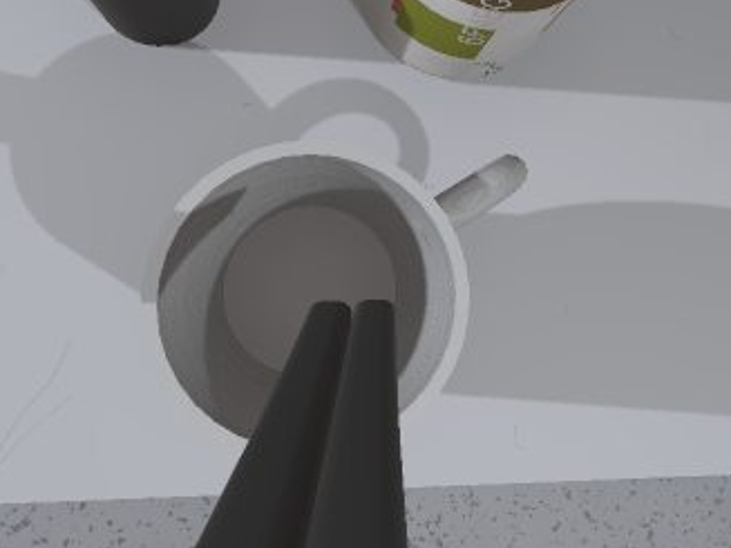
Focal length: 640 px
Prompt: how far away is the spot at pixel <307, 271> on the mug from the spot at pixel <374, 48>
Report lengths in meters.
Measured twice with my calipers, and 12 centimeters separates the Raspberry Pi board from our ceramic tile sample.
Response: approx. 0.089 meters

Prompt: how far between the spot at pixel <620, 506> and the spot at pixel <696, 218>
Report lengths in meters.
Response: approx. 0.119 meters

